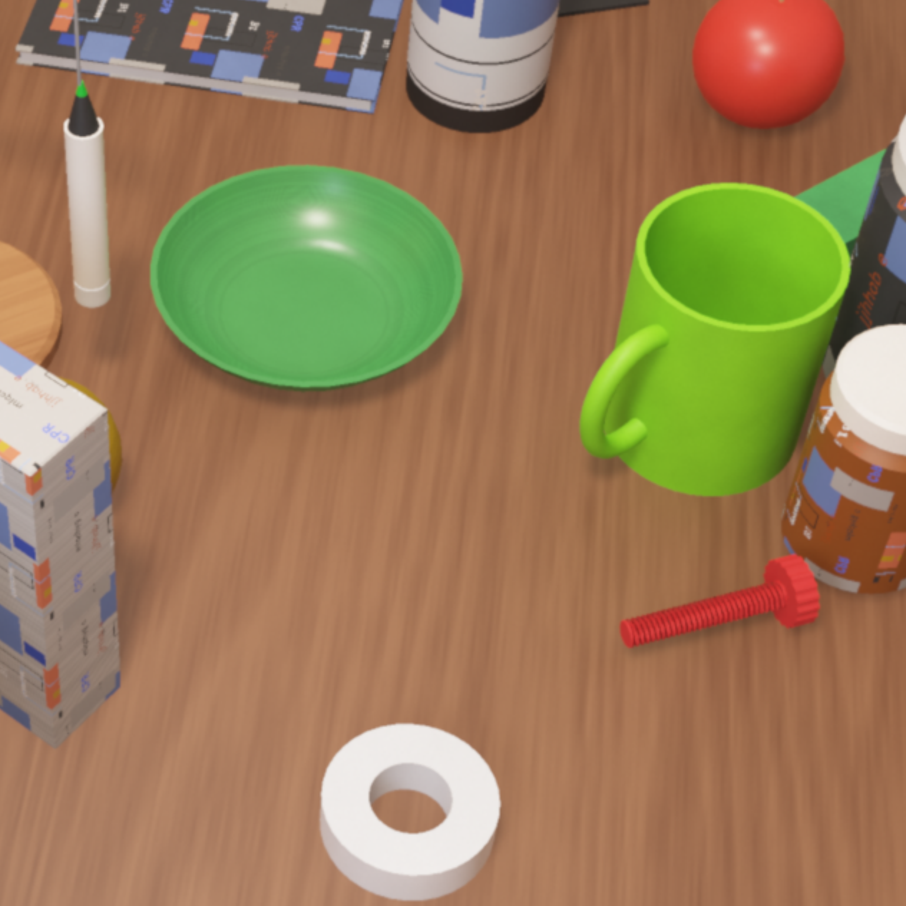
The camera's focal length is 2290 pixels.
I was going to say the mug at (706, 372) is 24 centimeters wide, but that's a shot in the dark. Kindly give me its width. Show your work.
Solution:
Distance ≈ 93.3 cm
Edge pixels: (623, 307), (818, 371)
Apparent size = sqrt((818 - 623)^2 + (371 - 307)^2) = 205 px
Real size = distance * apparent size / focal length = 93.3 * 205 / 2290 = 8.4 cm
